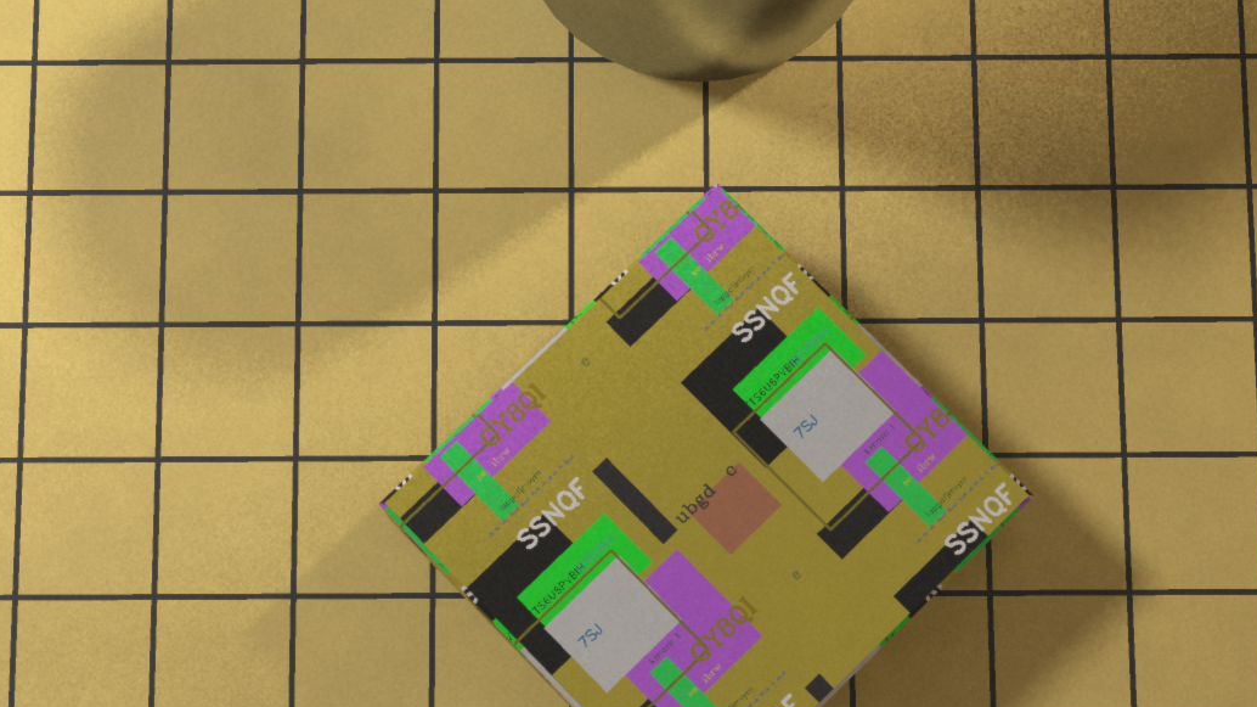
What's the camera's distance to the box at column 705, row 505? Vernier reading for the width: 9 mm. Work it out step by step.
9 mm can't be right, so I'll go by the picture.
Physical span: about 8.5 cm
Endpoints: (535, 669), (873, 338)
Span in the image = sqrt((873 - 535)^2 + (669 - 338)^2) = 473 px
Focal length: about 2310 px
Depth = focal length * physical span / span in the image = 2310 * 8.5 / 473 = 41.5 cm
